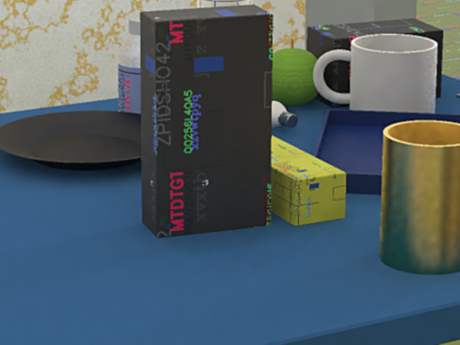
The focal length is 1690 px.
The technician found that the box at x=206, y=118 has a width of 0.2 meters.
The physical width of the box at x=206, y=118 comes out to 0.2 meters.
